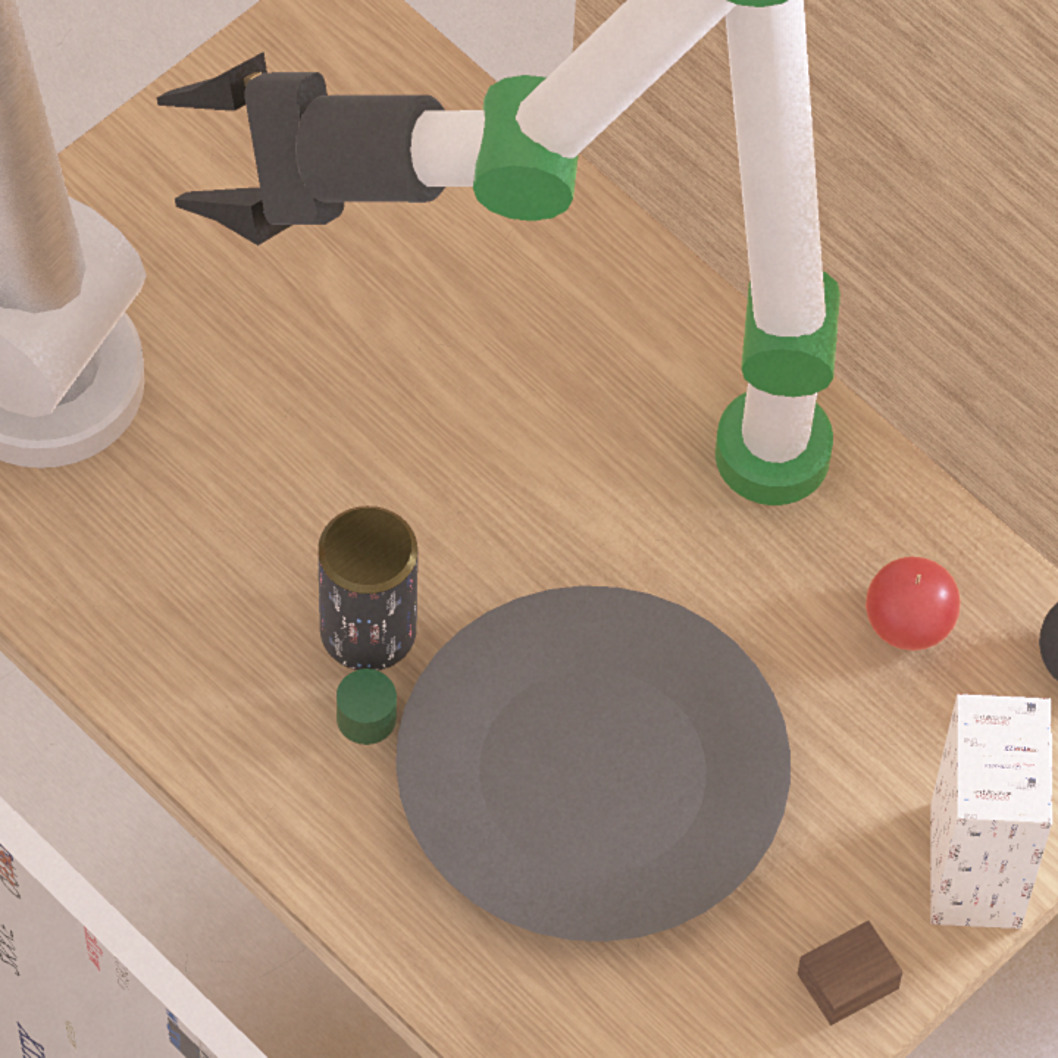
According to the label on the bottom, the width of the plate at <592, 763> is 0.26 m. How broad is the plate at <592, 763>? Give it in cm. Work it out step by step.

Real size ≈ 26.0 cm (from the question)
Answer: 26.0 cm
